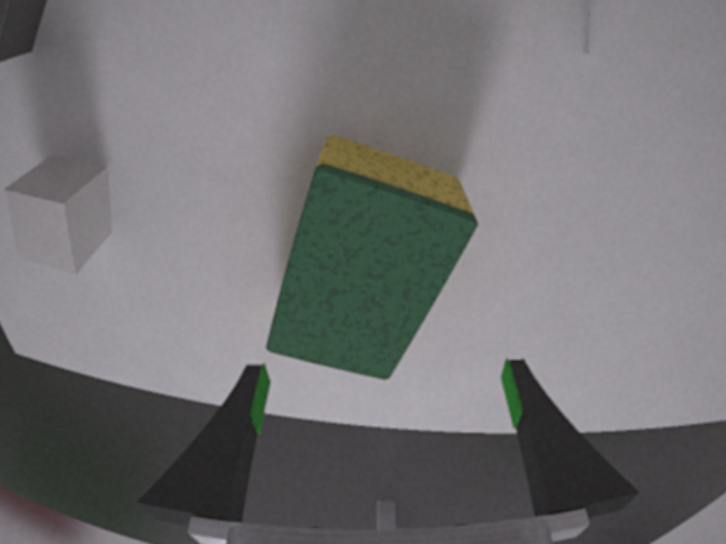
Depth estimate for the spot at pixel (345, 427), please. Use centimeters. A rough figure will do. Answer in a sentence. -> The depth is 167 cm.
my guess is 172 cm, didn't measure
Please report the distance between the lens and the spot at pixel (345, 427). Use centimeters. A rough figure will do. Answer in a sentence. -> The depth is 167 cm.
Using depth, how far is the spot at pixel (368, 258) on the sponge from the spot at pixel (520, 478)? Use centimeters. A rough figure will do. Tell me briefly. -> roughly 236 cm
